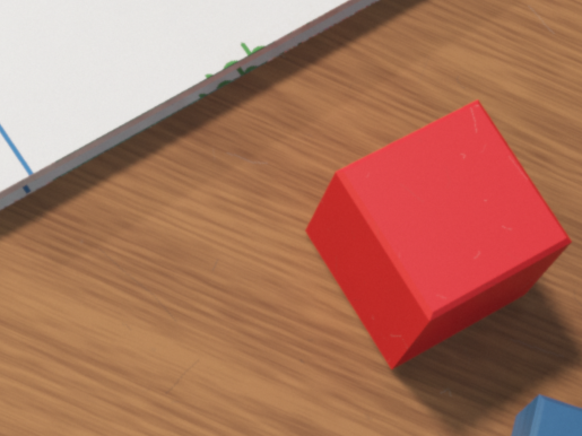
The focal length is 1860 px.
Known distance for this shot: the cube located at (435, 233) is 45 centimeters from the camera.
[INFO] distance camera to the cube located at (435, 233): 45 centimeters.
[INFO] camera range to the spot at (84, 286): 47.5 centimeters.
